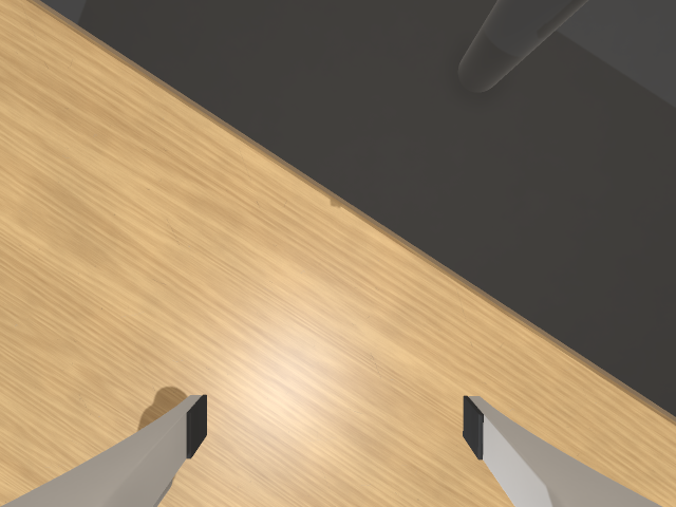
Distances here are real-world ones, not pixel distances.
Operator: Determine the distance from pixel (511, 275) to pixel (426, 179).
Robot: 30.2 cm
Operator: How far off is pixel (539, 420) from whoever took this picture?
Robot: 25.4 cm
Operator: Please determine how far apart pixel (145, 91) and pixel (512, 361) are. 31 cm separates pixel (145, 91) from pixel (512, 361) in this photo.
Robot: 31 cm
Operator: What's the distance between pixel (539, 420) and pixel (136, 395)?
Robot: 30.8 cm
